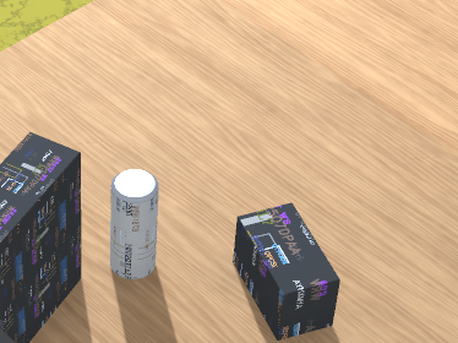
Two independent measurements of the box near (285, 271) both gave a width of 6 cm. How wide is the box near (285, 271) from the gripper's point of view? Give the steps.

True span ≈ 6.0 cm (your figure)
There's nothing to calculate: the width is 6.0 cm.
